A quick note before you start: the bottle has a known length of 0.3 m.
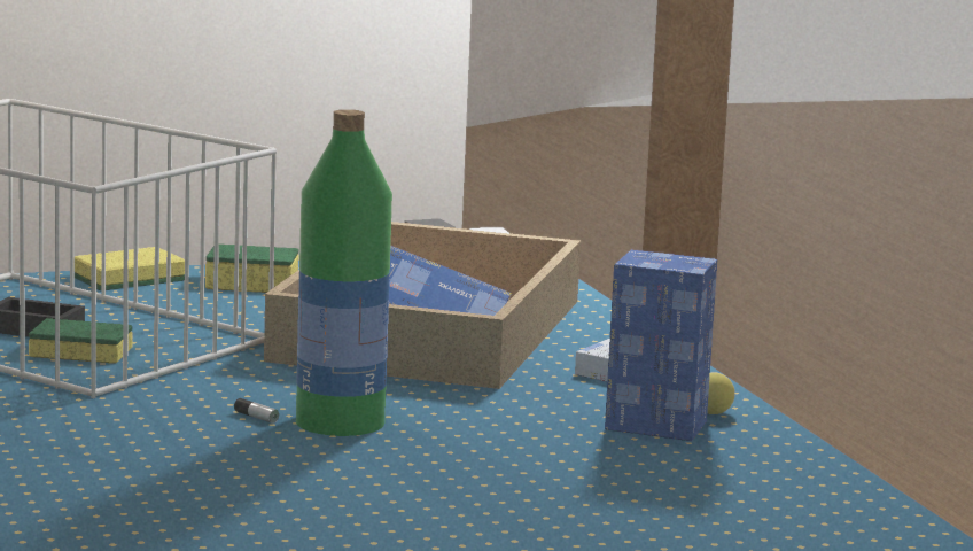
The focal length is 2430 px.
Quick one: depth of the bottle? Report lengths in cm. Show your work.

Actual size ≈ 30.0 cm, as given
Endpoints: (340, 435), (348, 109)
Size in the image = √((348 - 340)² + (435 - 109)²) = 326 px
Distance = focal length × actual size / size in the image = 2430 × 30.0 / 326 = 223.6 cm
